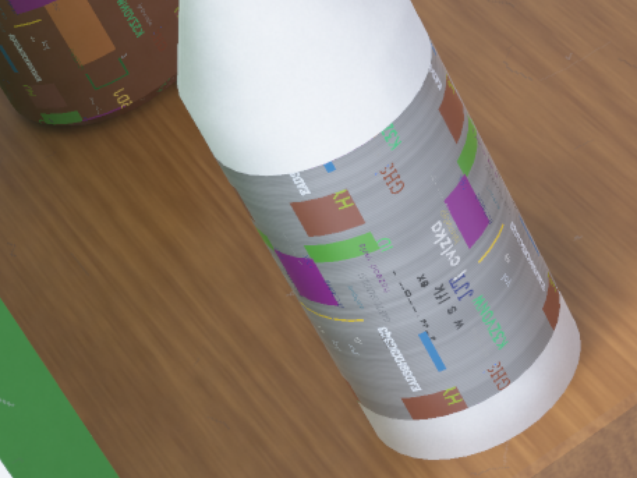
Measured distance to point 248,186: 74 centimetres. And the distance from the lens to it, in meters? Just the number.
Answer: 0.74
